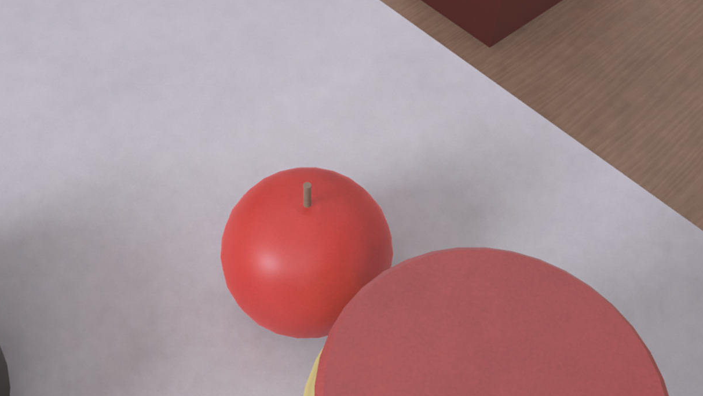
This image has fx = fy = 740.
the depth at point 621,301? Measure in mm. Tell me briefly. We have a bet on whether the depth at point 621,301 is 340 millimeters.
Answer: The depth is 288 millimeters.
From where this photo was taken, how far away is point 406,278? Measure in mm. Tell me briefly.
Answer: Point 406,278 sits about 178 millimeters away.
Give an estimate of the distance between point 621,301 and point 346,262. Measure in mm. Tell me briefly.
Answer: Roughly 120 millimeters.
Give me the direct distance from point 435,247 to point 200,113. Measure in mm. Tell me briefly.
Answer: Around 124 millimeters, point to point.
